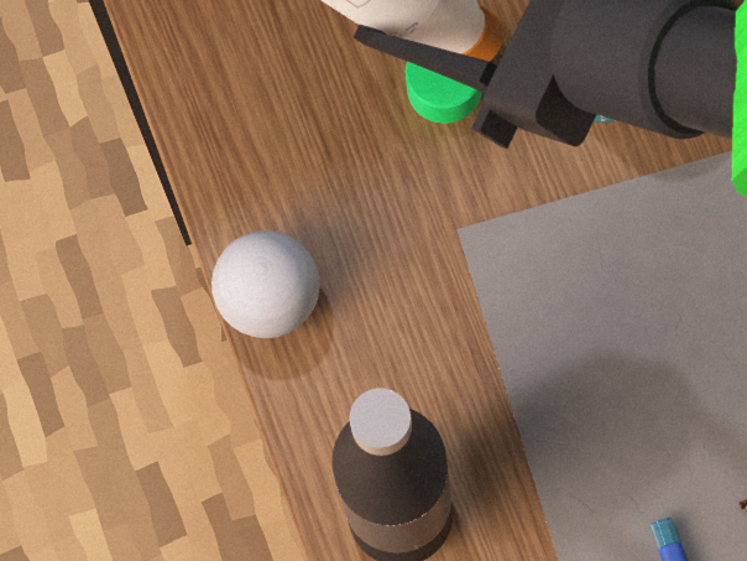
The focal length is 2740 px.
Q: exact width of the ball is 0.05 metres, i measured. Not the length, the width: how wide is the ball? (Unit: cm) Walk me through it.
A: Real size ≈ 5.0 cm (from the question)
No estimate is needed, so the answer is 5.0 cm.
